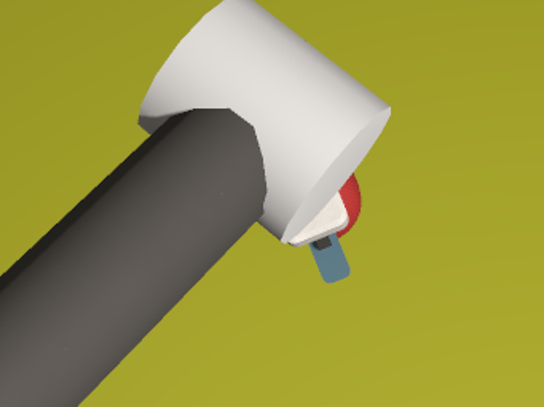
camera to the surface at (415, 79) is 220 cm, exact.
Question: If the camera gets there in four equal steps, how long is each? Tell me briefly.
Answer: That would be 55 cm.

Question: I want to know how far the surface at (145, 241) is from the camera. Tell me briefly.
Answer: The z-distance from the camera to the surface at (145, 241) is 51.4 cm.

